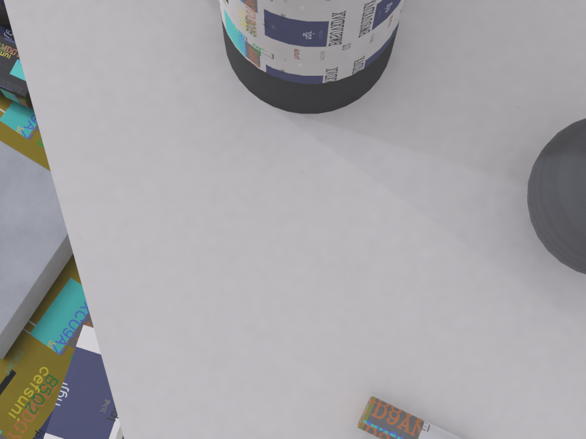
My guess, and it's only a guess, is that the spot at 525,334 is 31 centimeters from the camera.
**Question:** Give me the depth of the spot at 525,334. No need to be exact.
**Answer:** 48 centimeters.

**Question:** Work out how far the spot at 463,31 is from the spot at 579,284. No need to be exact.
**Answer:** 12 centimeters.

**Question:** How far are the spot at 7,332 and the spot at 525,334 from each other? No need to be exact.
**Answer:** 69 centimeters.

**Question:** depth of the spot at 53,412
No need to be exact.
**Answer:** 101 centimeters.

